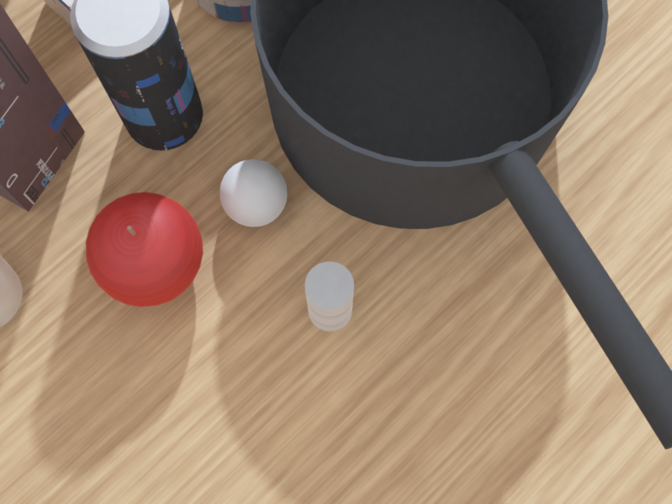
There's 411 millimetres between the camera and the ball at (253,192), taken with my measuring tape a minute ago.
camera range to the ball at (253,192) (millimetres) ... 411
